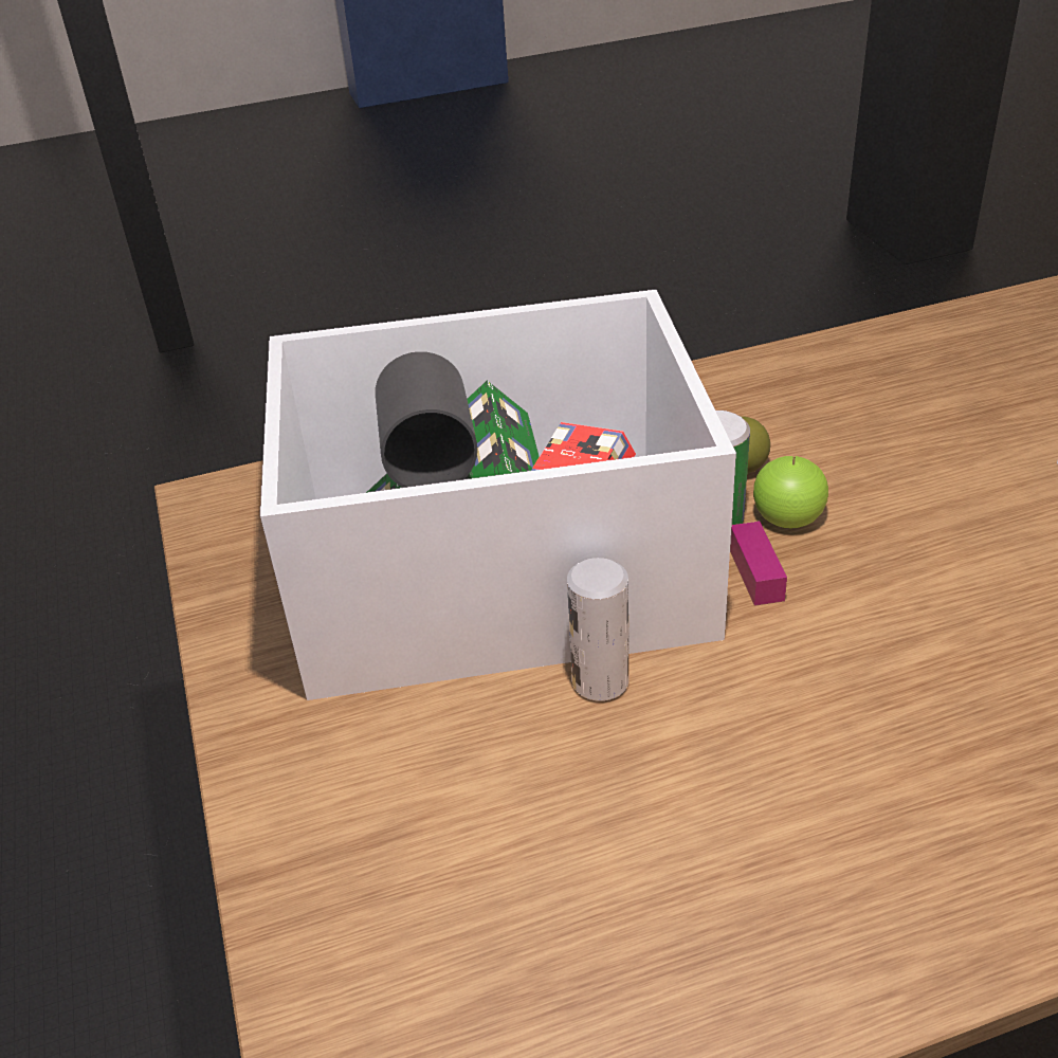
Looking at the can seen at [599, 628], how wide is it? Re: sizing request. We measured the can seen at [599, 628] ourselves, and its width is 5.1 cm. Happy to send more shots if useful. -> 5.1 cm
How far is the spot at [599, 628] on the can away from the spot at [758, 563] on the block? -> 22.9 cm
